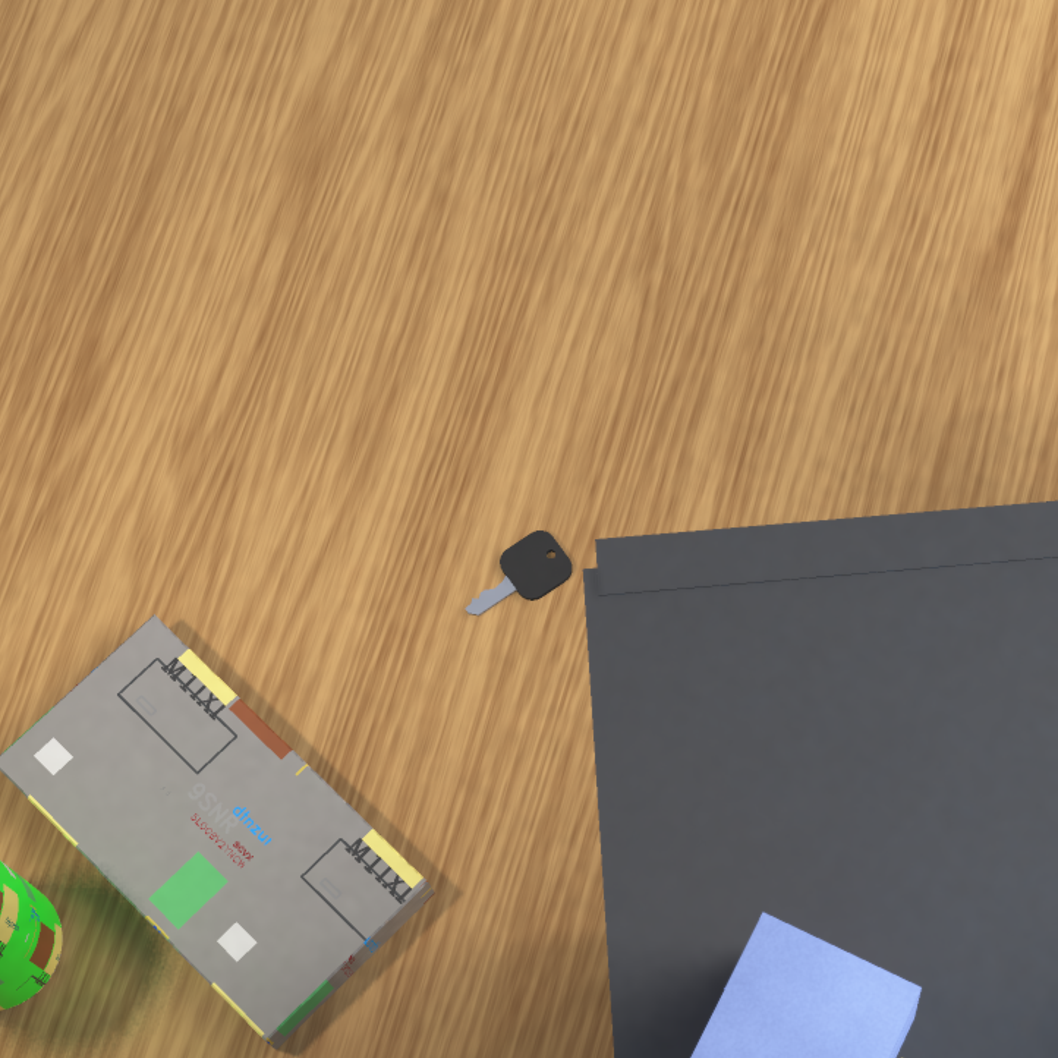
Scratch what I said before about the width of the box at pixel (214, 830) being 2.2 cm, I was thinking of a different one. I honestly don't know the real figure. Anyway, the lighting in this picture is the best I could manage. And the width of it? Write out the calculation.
Depth: about 101.2 cm
Edges: (133, 906), (292, 750)
Size in pixels = sqrt((292 - 133)^2 + (906 - 750)^2) = 223 px
Focal length: about 2550 px
Actual size = depth * size in pixels / focal length = 101.2 * 223 / 2550 = 8.9 cm
